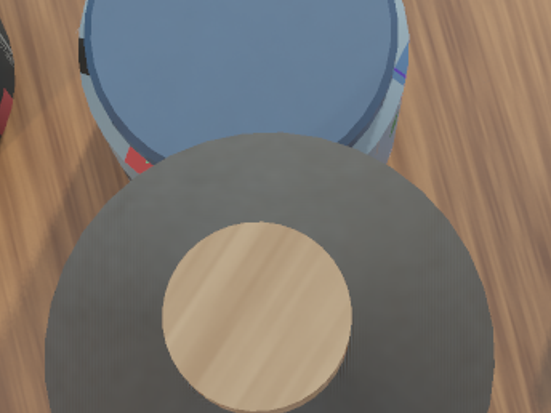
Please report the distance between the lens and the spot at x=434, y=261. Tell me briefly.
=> The spot at x=434, y=261 is at a depth of 395 millimeters.
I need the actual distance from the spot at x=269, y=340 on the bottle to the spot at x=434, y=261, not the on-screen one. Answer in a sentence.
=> In the real scene, the spot at x=269, y=340 on the bottle and the spot at x=434, y=261 are separated by 72 millimeters, point to point.
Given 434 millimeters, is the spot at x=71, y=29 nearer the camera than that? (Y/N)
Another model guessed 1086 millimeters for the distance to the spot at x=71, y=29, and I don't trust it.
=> N
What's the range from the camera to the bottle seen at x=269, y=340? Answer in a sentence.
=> The distance from the camera to the bottle seen at x=269, y=340 is 331 millimeters.
